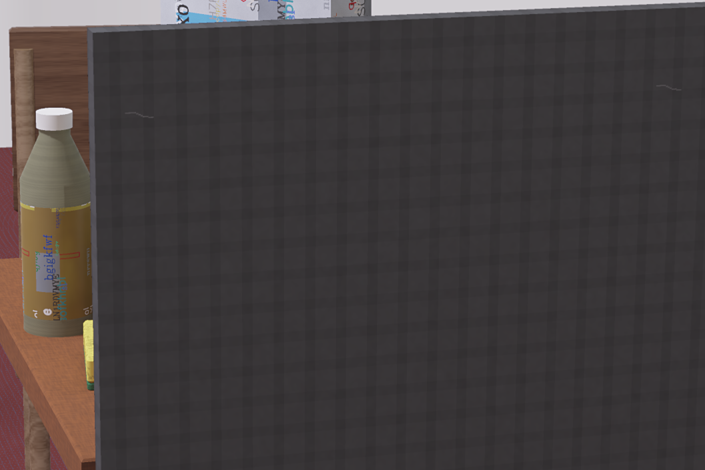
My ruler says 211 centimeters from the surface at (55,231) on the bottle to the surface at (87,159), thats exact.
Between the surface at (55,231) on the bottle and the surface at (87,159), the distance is 211 centimeters.
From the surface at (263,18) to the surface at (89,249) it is 32 centimeters.
